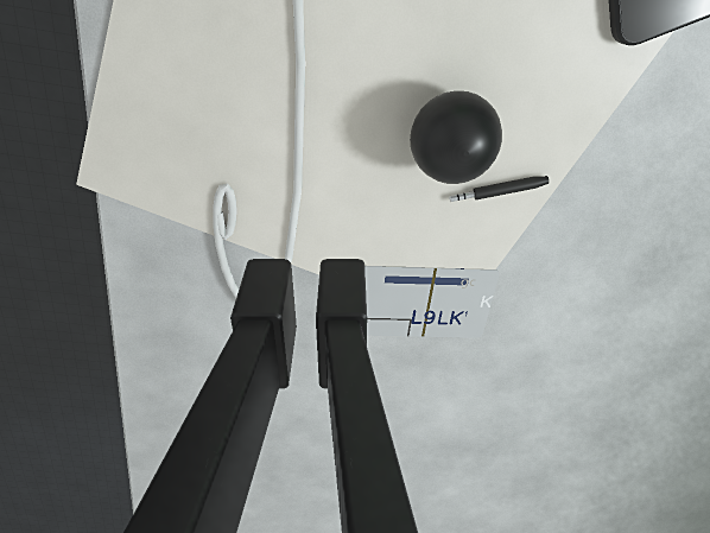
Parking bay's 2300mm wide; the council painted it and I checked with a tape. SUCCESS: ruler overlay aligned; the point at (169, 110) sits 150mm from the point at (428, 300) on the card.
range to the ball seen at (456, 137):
175mm
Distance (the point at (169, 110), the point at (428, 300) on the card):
150mm
